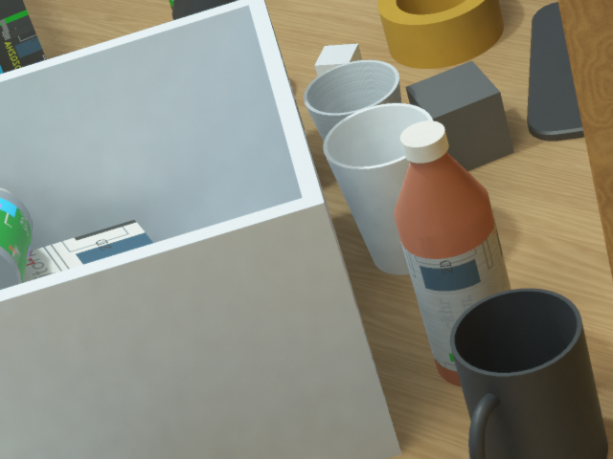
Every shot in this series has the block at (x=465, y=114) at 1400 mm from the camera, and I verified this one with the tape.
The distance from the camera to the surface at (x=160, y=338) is 1093 mm.
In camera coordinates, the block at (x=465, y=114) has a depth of 1400 mm.
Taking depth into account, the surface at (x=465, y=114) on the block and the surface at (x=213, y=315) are 395 mm apart.
